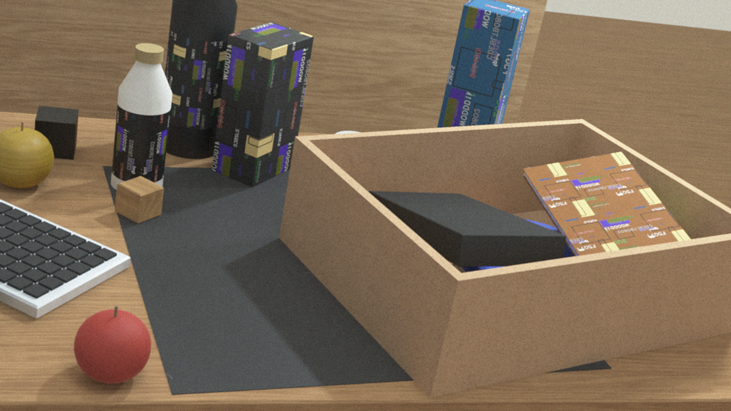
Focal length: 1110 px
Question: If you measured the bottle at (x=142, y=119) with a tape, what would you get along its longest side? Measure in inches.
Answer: Estimated 5.8 inches.

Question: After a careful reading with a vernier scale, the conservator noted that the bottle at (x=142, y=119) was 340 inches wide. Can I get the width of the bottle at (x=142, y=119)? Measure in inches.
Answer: That 340 inches doesn't fit this picture. I'd estimate 2.2 inches.

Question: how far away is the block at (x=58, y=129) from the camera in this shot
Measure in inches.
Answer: It's roughly 50 inches from the lens.

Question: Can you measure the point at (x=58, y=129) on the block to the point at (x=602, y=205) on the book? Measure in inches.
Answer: approx 24.2 inches

